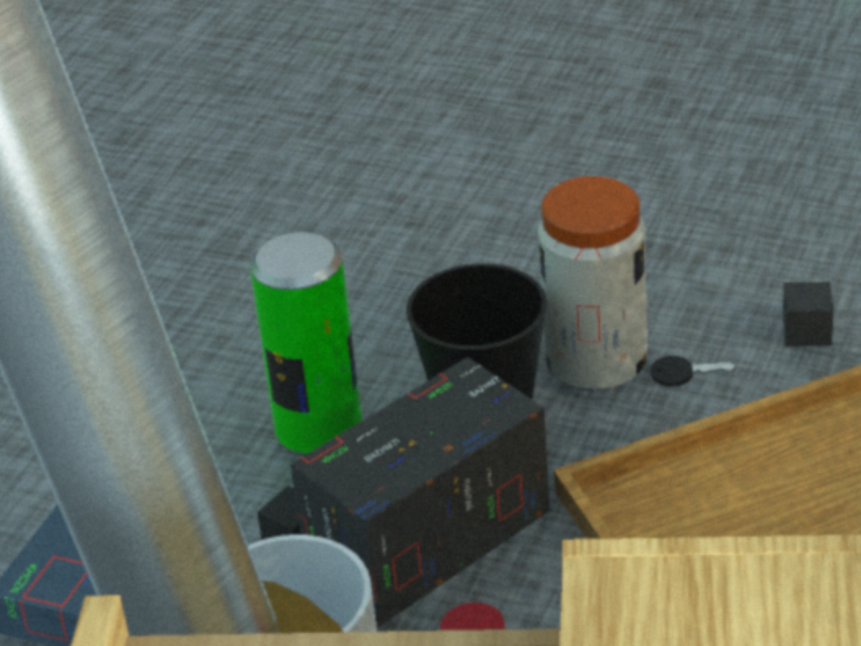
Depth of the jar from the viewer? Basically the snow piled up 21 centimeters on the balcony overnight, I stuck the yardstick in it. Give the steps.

Actual span ≈ 13.4 cm
Edge pixels: (590, 176), (595, 388)
Apparent span = sqrt((595 - 590)^2 + (388 - 176)^2) = 212 px
Focal length ≈ 2170 px
Depth = focal length * actual span / apparent span = 2170 * 13.4 / 212 = 137.2 cm
